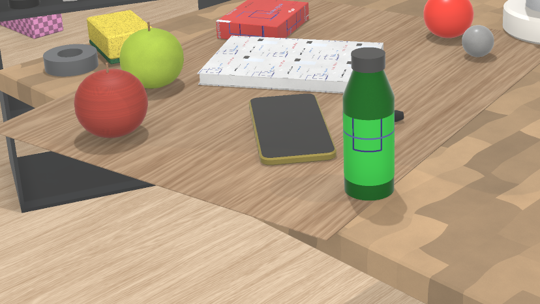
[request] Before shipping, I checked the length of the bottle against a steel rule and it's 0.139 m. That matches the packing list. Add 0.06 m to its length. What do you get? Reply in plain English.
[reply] That would be 0.199 m.
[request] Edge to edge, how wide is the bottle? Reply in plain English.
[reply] 0.045 m
